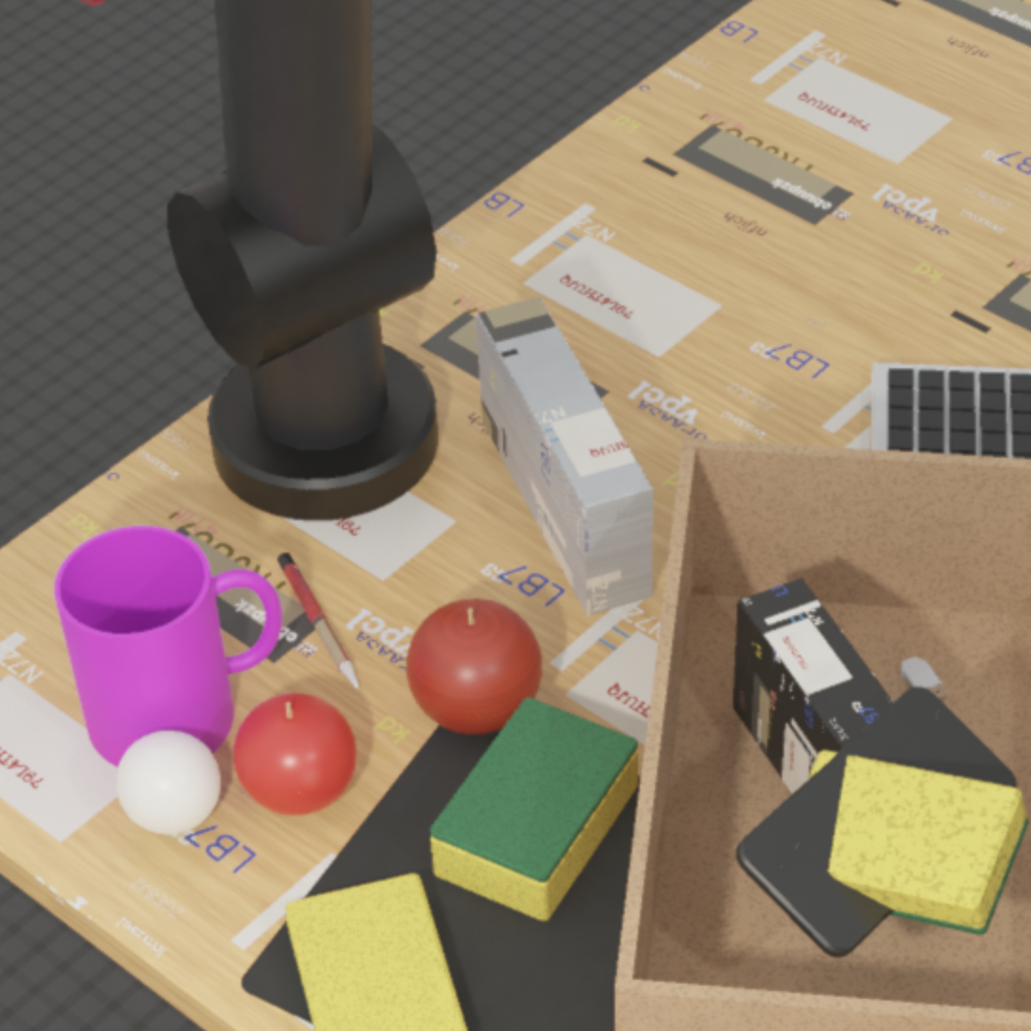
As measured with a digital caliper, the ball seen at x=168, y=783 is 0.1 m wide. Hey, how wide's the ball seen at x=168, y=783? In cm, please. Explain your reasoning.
True size = 10.0 cm (given)
Answer: 10.0 cm
